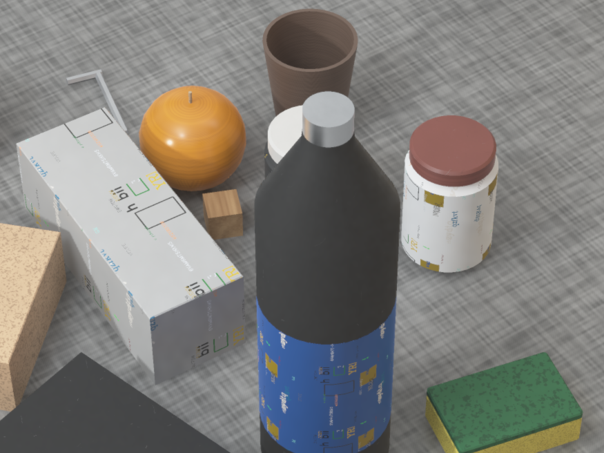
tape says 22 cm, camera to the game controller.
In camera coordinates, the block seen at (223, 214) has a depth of 153 cm.
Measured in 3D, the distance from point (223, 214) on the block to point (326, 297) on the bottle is 30 cm.
